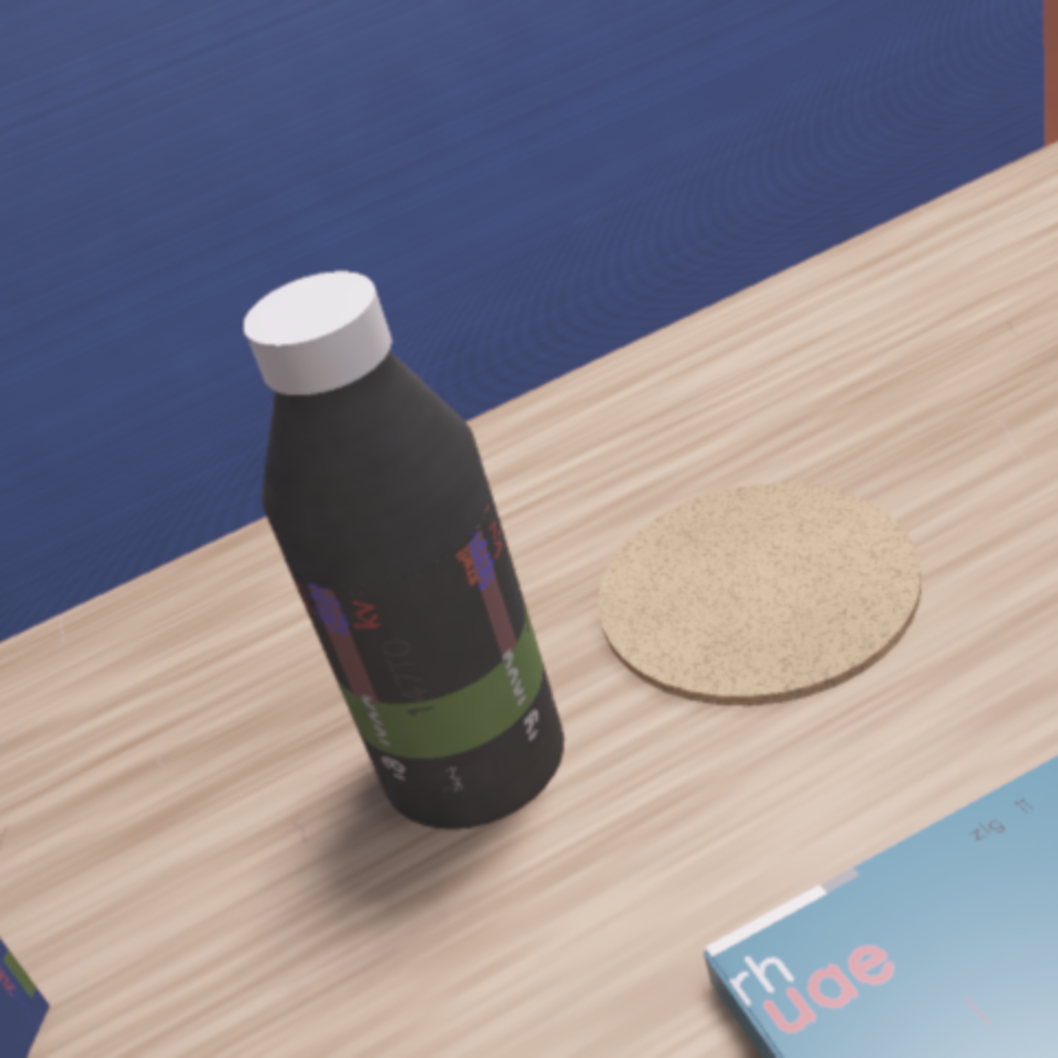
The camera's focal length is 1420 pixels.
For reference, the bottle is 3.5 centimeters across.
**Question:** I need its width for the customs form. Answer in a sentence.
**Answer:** For the bottle, the width is 3.5 centimeters.

